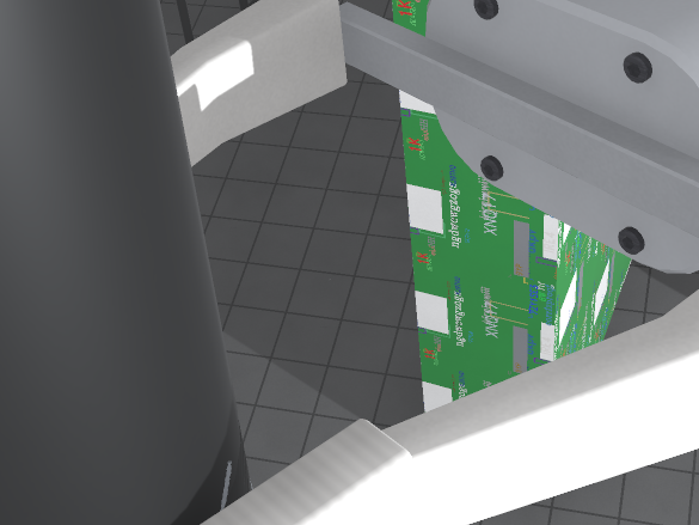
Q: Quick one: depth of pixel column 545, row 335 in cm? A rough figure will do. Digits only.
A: 52
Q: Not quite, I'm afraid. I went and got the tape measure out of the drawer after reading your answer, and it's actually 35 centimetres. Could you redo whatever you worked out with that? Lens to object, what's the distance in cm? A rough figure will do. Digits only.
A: 35
